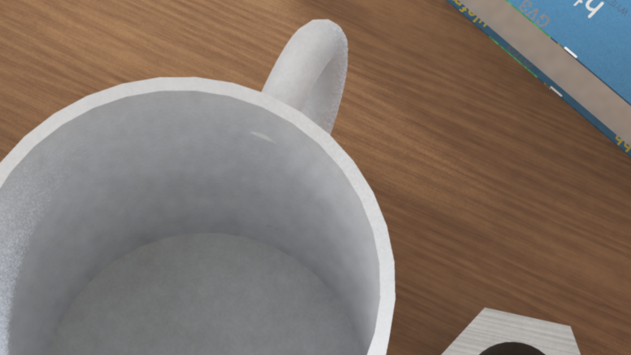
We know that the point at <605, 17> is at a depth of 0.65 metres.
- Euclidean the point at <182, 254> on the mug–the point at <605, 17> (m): 0.175
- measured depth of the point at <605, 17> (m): 0.65
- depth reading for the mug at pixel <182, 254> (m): 0.659
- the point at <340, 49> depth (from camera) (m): 0.574
